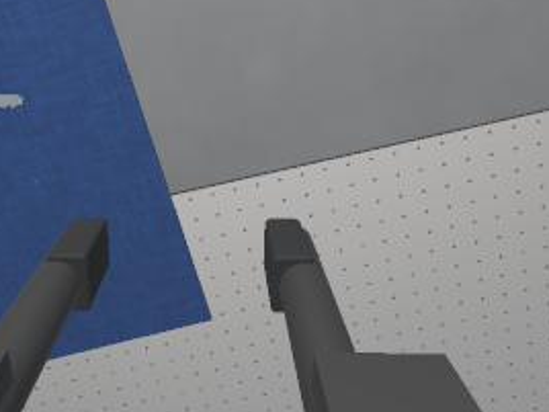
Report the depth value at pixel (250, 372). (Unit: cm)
116.6
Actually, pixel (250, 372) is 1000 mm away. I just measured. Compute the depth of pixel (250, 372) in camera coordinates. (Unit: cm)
100
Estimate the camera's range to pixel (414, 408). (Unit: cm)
6.3
